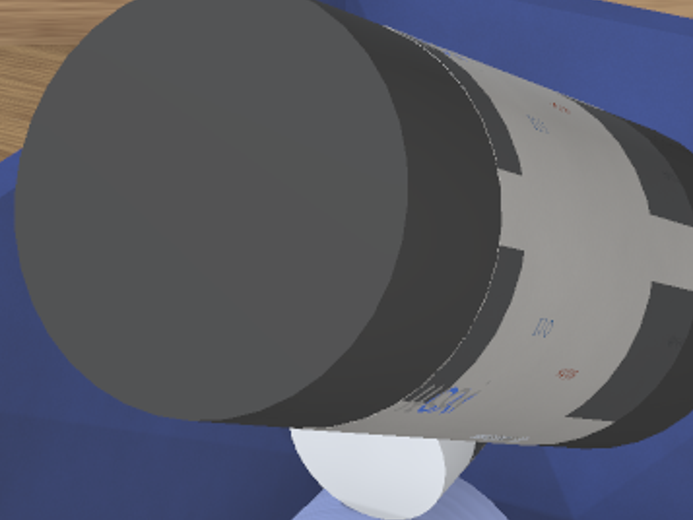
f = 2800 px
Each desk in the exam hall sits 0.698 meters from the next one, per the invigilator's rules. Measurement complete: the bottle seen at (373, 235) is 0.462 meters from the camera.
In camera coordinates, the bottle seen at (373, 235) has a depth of 0.462 meters.
